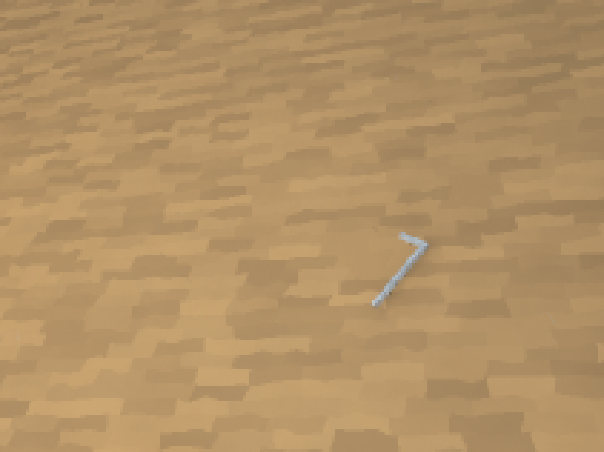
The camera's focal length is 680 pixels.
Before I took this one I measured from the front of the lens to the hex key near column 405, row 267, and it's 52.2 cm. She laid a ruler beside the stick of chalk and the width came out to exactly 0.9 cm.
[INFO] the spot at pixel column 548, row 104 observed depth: 60.5 cm
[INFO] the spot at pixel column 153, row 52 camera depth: 85.2 cm
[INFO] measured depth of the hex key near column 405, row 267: 52.2 cm
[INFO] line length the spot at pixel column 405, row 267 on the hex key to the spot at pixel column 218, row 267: 16.3 cm
